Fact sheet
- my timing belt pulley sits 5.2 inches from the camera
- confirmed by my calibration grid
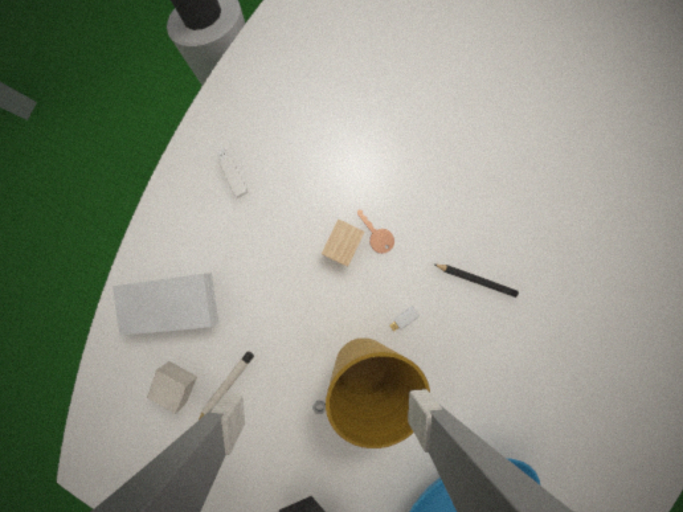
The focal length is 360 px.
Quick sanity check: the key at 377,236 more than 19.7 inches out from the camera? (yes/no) No
